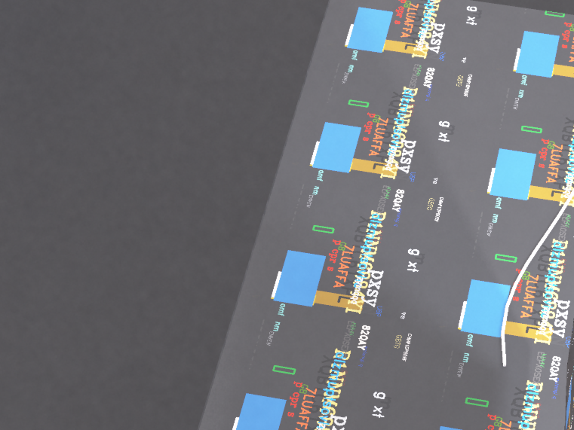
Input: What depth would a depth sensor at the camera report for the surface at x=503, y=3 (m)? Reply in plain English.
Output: The surface at x=503, y=3 is at a depth of 3.46 metres.
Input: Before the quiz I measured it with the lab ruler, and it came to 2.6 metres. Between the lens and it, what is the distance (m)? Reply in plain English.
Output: In camera coordinates, the surface at x=503, y=3 has a depth of 2.6 metres.
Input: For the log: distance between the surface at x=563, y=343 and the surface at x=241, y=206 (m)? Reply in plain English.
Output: The surface at x=563, y=343 and the surface at x=241, y=206 are 0.81 metres apart.
